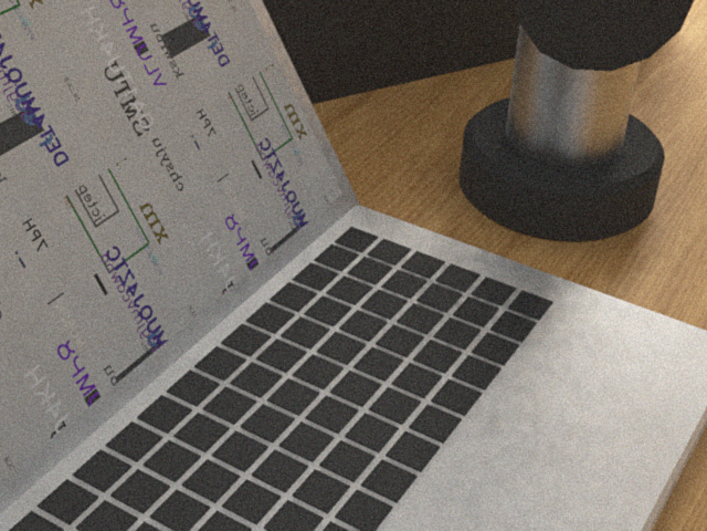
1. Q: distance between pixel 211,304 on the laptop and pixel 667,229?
approx. 25.6 cm
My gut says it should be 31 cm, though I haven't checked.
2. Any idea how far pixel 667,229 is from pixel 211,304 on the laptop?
approx. 25.6 cm
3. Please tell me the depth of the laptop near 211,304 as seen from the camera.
approx. 51.2 cm
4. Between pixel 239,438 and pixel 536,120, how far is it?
approx. 24 cm
